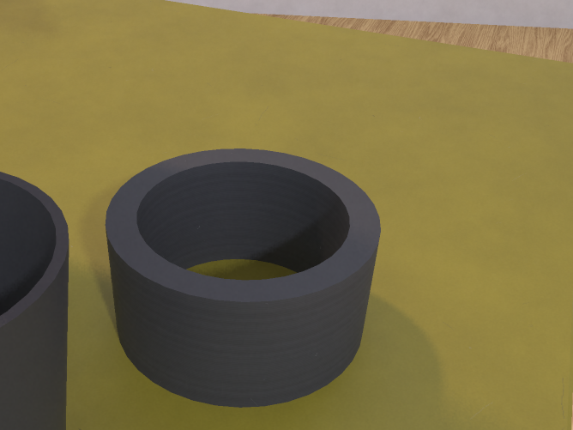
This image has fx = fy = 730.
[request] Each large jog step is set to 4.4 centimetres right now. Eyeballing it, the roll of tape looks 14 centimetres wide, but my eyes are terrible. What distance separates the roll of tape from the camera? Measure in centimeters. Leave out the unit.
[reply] 23
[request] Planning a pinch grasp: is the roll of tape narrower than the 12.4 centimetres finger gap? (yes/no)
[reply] yes
